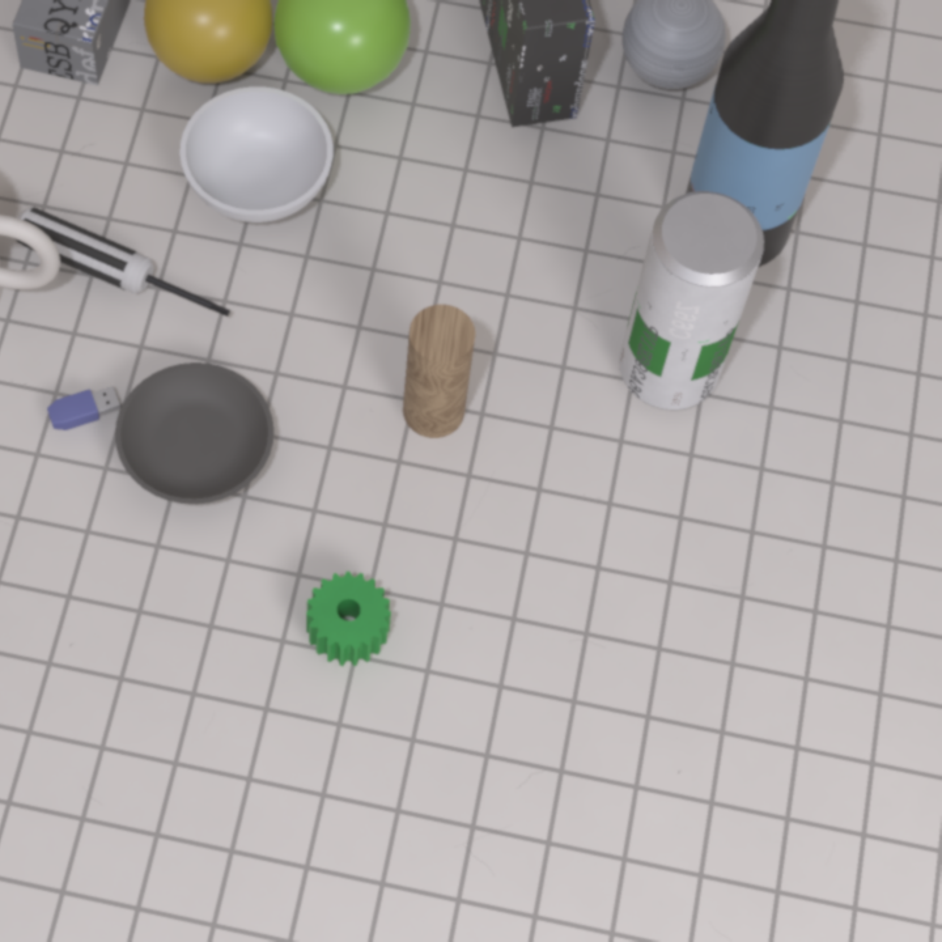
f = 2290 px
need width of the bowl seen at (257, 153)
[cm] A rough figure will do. 8 centimeters.
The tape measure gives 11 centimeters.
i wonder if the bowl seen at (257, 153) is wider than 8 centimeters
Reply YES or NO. YES.
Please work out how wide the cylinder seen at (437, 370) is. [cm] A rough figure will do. 4 centimeters.
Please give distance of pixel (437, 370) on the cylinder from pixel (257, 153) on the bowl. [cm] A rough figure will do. 28 centimeters.
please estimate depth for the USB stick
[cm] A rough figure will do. 160 centimeters.
